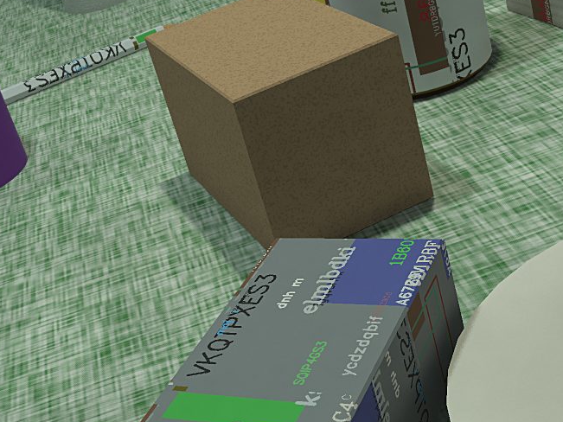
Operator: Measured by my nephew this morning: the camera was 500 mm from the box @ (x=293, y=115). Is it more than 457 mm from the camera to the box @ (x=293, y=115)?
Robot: Yep
